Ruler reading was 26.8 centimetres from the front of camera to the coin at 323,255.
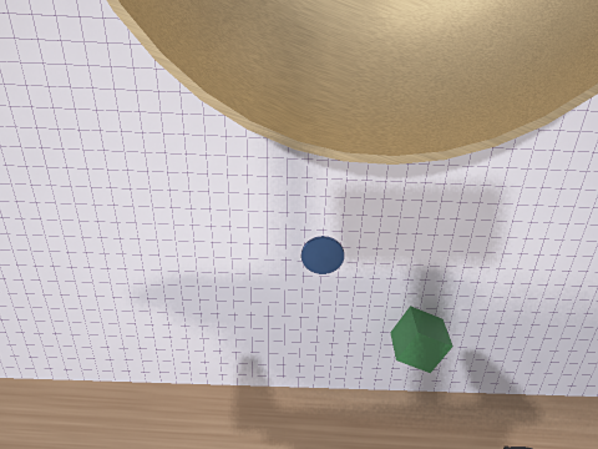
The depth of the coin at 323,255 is 26.8 centimetres.
